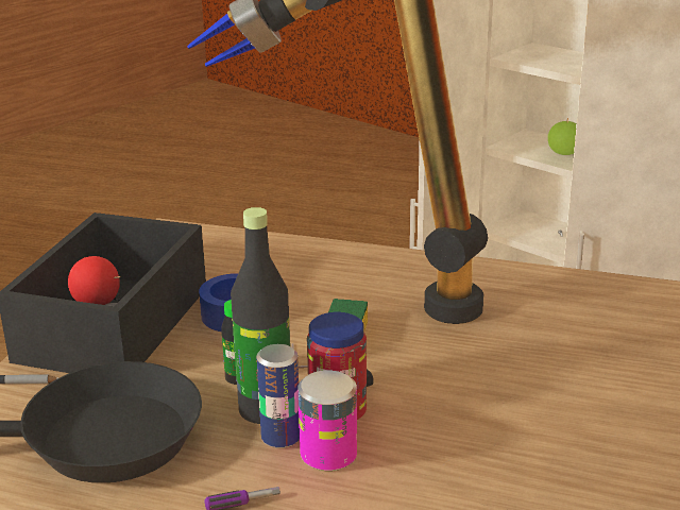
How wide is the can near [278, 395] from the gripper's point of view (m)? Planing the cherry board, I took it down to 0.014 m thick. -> Somewhere near 0.05 m.
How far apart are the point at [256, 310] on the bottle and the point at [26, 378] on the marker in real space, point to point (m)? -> ~0.4 m
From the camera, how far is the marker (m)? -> Estimated at 1.53 m.
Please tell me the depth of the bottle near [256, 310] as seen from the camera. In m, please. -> Maybe 1.35 m.
